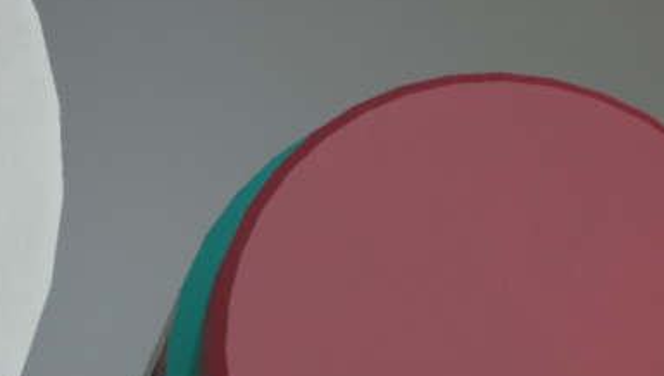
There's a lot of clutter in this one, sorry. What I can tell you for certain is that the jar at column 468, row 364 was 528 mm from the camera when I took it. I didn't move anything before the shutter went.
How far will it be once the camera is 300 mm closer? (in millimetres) 228 mm
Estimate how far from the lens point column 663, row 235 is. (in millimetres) About 538 mm
